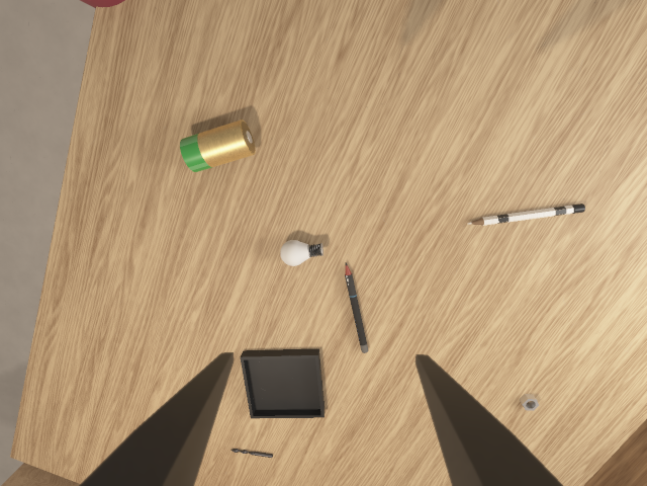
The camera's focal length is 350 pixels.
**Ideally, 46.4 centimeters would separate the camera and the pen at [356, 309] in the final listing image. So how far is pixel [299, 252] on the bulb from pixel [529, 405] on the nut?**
My estimate is 32.4 centimeters.

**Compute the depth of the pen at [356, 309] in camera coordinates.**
That's 37.7 centimeters.

